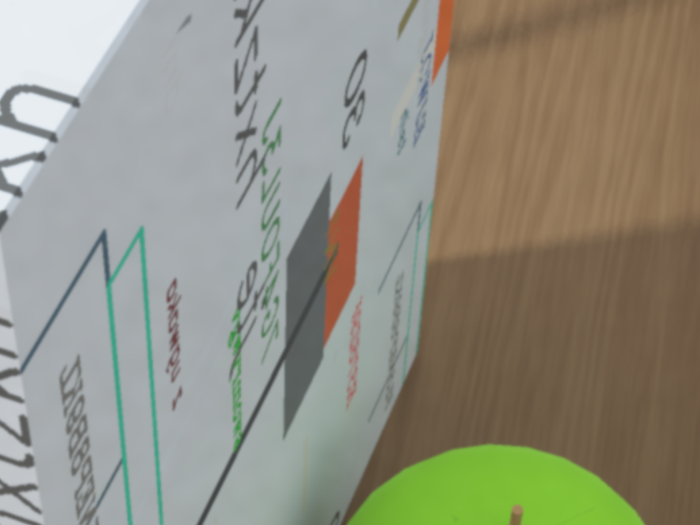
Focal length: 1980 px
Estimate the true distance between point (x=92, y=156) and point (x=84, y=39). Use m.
roughly 0.015 m
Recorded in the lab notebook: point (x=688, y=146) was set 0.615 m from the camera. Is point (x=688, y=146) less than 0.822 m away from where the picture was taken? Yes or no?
yes
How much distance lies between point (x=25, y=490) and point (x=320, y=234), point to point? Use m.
It comes to 0.133 m.
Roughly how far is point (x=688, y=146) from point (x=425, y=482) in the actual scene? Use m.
It comes to 0.207 m.
